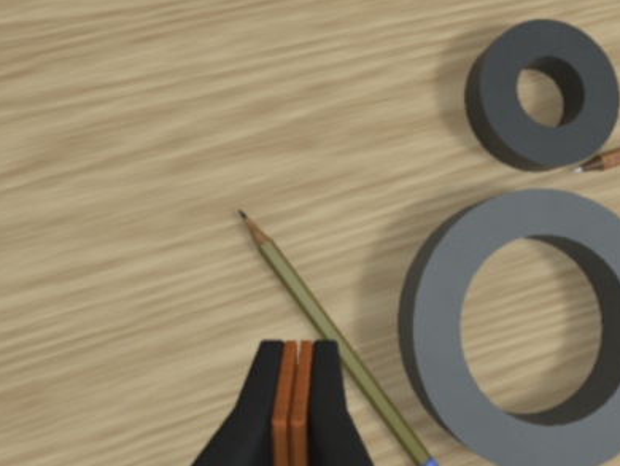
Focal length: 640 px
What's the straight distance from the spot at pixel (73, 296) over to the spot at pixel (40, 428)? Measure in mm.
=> About 50 mm.
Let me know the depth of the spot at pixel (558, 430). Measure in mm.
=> About 255 mm.
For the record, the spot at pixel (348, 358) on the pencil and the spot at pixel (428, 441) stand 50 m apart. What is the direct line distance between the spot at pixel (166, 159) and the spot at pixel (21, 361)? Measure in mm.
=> About 94 mm.
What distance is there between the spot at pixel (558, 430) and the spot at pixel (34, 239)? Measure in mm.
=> About 220 mm.
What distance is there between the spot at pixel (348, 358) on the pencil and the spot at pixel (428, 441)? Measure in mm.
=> About 50 mm, going by the photo. Is 50 m a typo?
